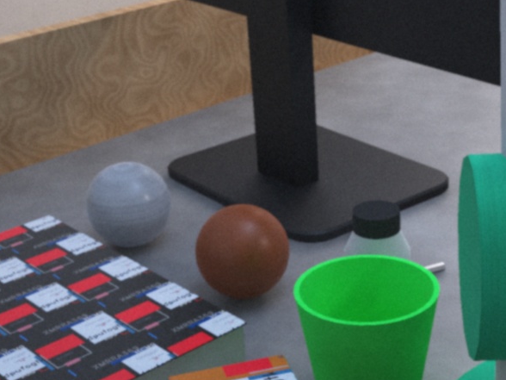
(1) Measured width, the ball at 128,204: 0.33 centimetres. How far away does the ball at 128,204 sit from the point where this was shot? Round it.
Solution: Approximately 80 centimetres.
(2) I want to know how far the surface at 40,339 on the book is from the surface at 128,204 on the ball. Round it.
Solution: Approximately 18 centimetres.
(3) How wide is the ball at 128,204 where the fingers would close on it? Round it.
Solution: Roughly 6 centimetres. The 0.33 centimetres figure must have the wrong number or unit.
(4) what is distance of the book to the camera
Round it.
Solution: Approximately 66 centimetres.
